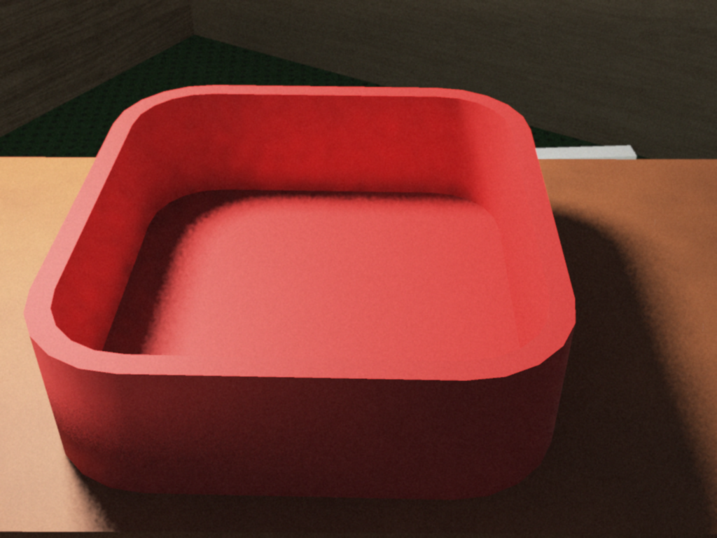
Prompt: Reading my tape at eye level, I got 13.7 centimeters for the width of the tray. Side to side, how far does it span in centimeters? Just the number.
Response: 13.7

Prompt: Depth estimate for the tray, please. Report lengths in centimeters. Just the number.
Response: 29.3

